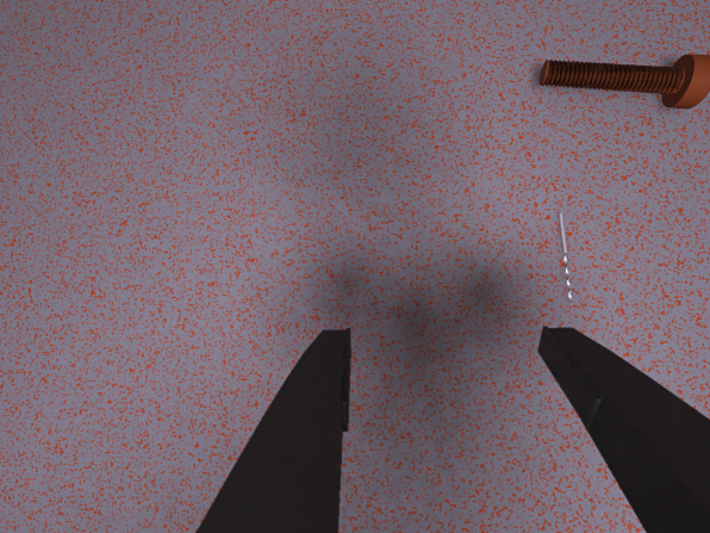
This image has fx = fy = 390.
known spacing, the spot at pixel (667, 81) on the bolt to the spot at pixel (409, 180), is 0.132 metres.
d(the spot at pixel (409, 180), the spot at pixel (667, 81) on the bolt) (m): 0.132
